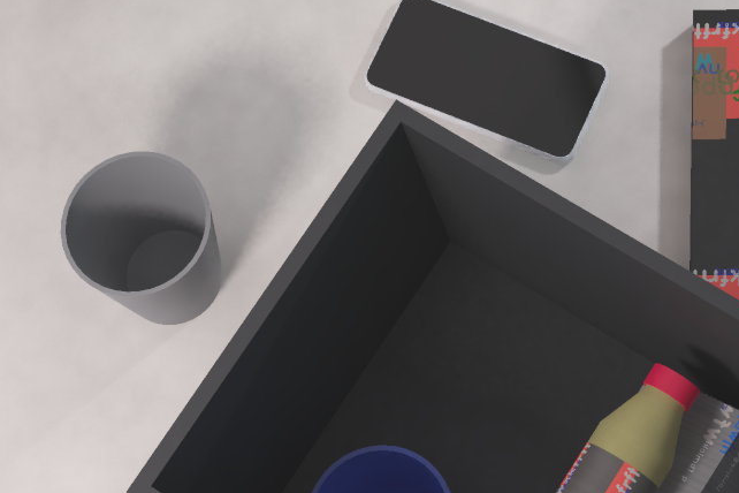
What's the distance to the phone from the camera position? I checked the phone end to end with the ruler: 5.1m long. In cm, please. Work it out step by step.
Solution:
5.1m can't be right, so I'll go by the picture.
Physical size ≈ 14.5 cm
Endpoints: (382, 36), (591, 117)
Apparent size = √((591 − 382)² + (117 − 36)²) = 224 px
Focal length ≈ 3130 px
Depth = focal length × physical size ÷ apparent size = 3130 × 14.5 ÷ 224 = 202.6 cm
